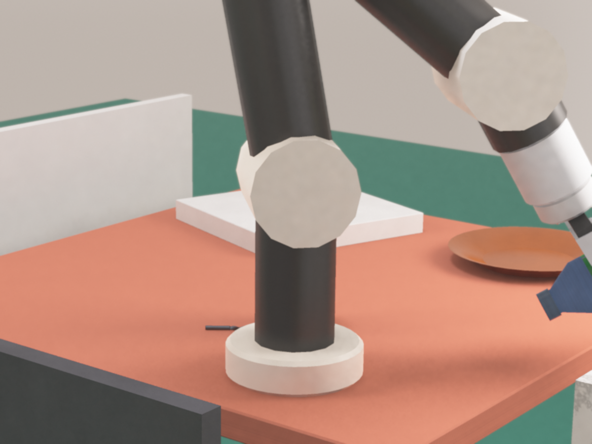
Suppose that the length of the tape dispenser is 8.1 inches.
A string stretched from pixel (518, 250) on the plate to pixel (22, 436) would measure 35.1 inches.
